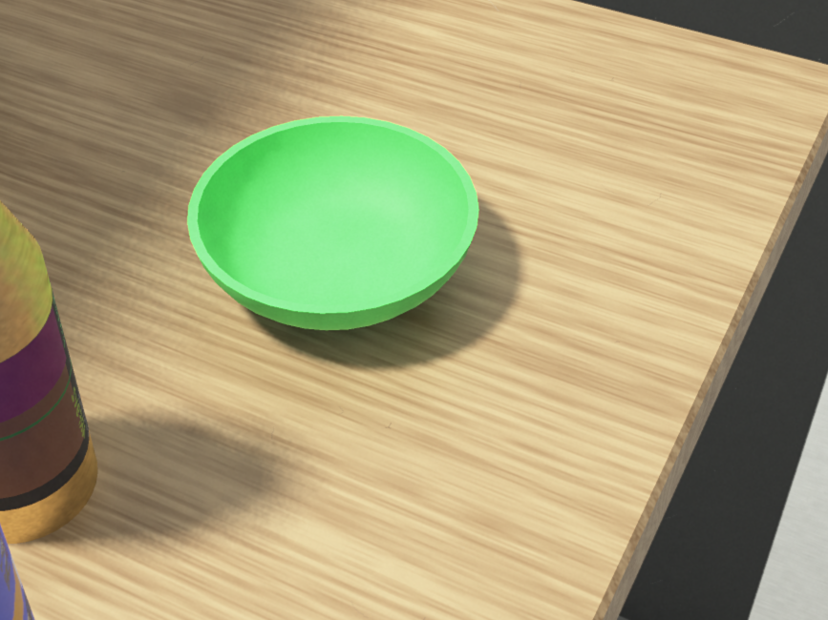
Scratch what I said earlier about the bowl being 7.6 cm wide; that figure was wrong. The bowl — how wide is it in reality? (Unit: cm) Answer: approx. 8.7 cm
